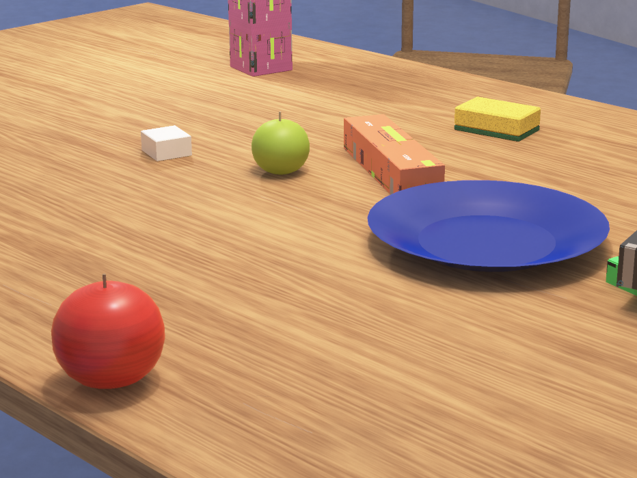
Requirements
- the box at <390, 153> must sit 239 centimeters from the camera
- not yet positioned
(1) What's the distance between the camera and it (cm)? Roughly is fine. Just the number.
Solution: 135
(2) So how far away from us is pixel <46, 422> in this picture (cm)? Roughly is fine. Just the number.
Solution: 95
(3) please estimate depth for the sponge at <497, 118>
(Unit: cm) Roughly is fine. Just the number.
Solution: 151
